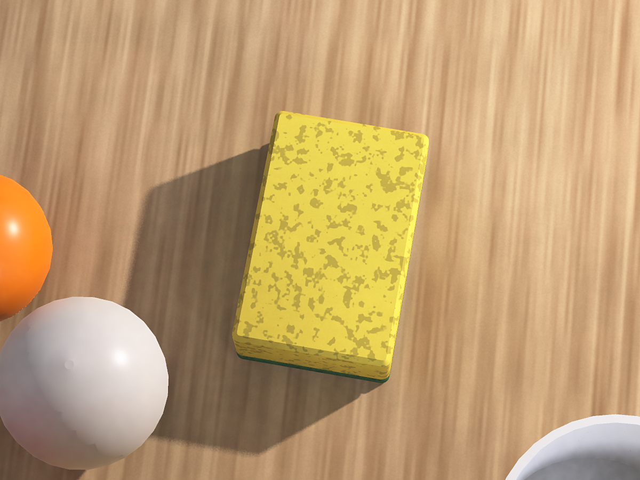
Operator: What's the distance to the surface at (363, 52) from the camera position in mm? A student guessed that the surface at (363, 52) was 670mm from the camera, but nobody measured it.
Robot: 791mm
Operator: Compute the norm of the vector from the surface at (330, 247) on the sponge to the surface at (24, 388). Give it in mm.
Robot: 131mm
